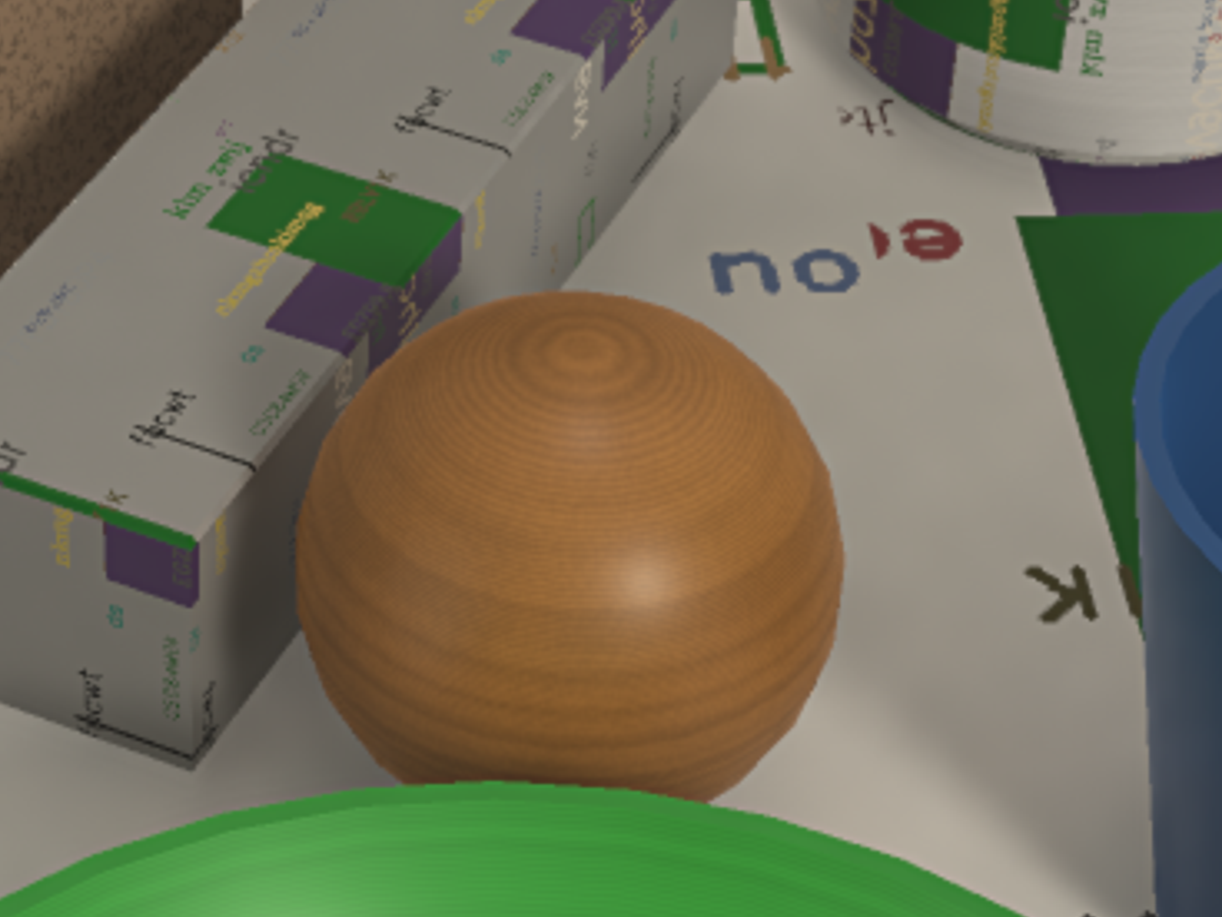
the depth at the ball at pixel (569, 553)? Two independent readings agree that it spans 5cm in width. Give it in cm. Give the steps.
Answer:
Actual span = 5.0 cm, as given
Endpoints: (296, 527), (843, 559)
Apparent span = √((843 − 296)² + (559 − 527)²) = 548 px
Focal length ≈ 4390 px
Distance from the camera = focal length × actual span / apparent span = 4390 × 5.0 / 548 = 40.1 cm
